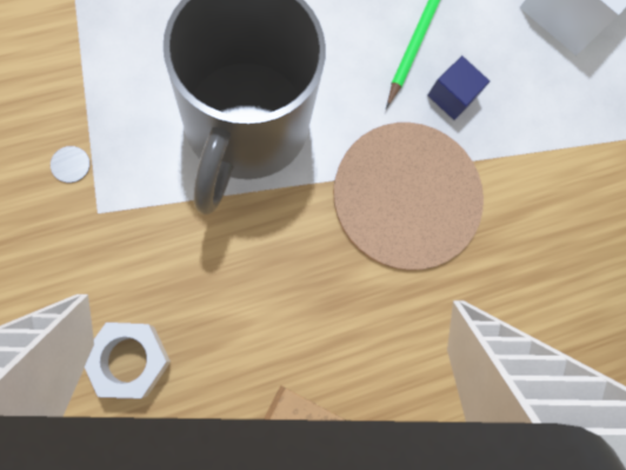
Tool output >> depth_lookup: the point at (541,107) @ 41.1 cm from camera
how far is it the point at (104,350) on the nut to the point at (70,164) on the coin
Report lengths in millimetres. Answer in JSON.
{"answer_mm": 114}

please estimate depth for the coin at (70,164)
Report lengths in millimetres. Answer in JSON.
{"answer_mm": 371}

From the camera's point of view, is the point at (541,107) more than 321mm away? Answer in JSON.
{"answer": true}

